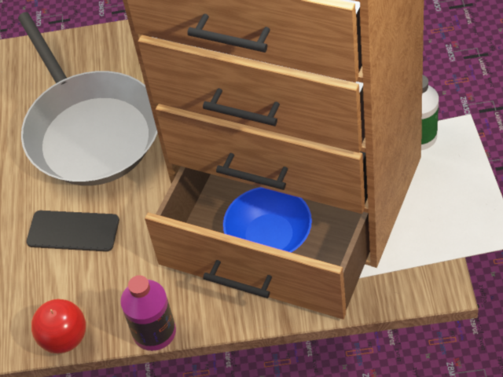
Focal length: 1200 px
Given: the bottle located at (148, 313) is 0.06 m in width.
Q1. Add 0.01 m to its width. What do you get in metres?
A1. 0.07 m

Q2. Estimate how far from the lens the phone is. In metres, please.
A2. 1.8 m

